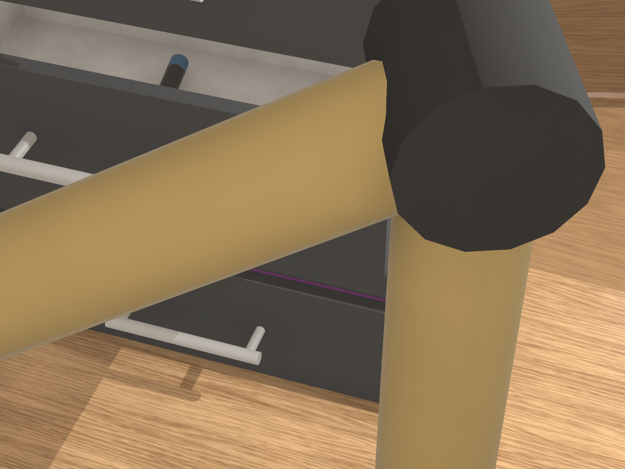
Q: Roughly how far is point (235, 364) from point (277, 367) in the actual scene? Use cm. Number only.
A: 3.9
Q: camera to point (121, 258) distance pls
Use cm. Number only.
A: 56.9
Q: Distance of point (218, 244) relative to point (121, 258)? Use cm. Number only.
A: 4.5
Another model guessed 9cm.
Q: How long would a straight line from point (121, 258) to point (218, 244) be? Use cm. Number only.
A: 4.5
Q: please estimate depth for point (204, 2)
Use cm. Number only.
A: 77.8
